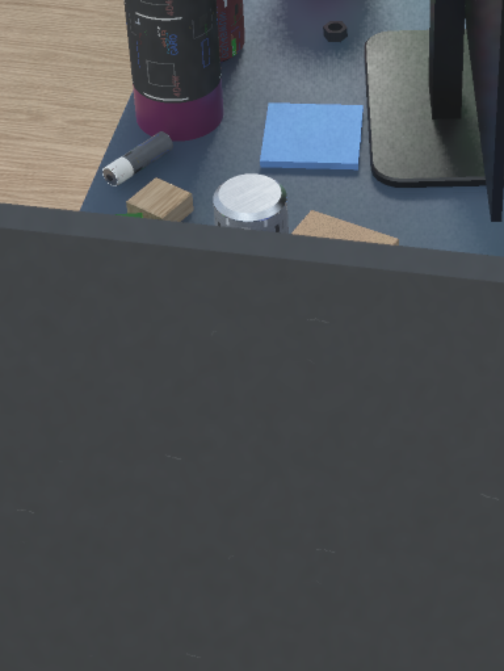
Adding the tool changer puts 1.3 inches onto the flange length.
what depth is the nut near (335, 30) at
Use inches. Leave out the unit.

69.4

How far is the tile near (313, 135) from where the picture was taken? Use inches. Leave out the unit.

64.5

